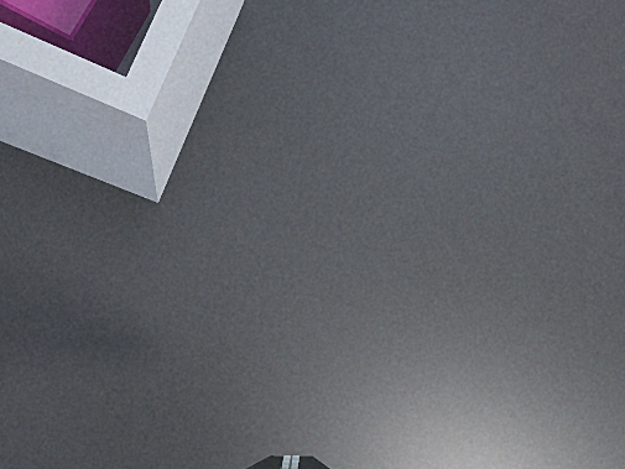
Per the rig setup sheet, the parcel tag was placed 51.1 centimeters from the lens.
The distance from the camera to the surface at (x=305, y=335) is 21.2 centimeters.
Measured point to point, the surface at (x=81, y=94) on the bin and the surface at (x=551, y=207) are 20.8 centimeters apart.
